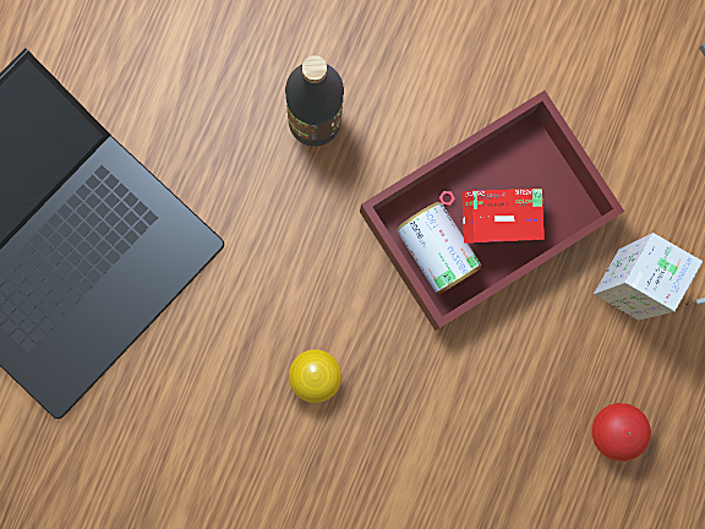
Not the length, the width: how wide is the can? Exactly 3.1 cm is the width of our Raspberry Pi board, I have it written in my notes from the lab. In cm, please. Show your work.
Depth ≈ 178.6 cm
Opposite edges: (417, 261), (460, 233)
Span in pixels = √((460 − 417)² + (261 − 233)²) = 51 px
Focal length ≈ 1300 px
Real span = depth × span in pixels / focal length = 178.6 × 51 / 1300 = 7.0 cm
